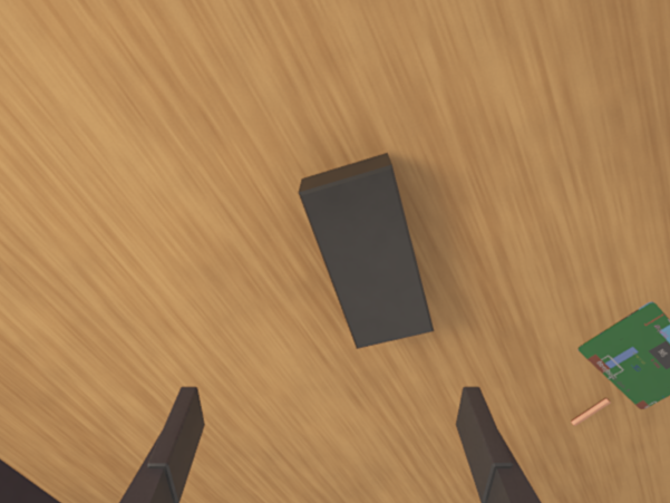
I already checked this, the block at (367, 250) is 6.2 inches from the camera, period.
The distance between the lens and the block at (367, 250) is 6.2 inches.
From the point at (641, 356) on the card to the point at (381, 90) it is 7.1 inches.
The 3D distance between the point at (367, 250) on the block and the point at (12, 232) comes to 6 inches.
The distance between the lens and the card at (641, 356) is 8 inches.
